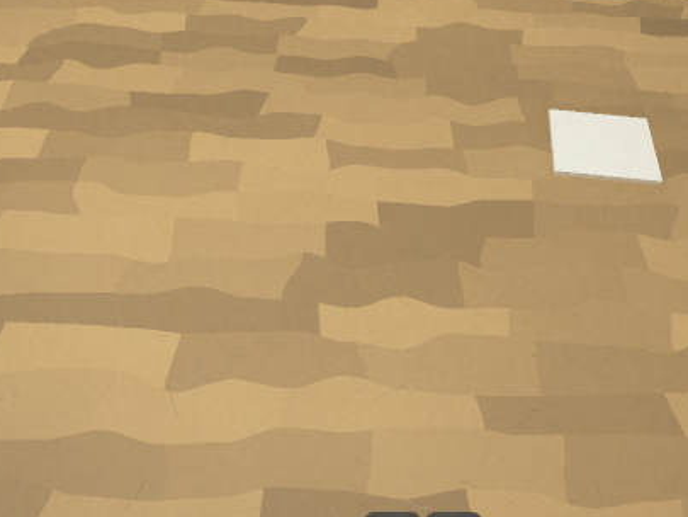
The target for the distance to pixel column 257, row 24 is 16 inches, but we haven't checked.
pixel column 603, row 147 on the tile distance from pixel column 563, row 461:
6 inches.
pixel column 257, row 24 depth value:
15 inches.
